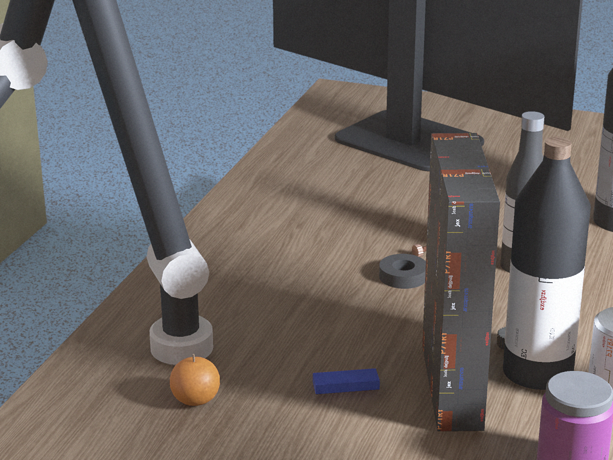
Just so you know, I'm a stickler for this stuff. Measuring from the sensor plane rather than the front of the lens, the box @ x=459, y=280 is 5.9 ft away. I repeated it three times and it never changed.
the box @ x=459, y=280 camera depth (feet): 5.9
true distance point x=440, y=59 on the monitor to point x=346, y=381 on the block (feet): 3
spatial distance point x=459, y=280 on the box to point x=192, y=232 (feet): 2.5
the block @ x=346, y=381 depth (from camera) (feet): 6.5
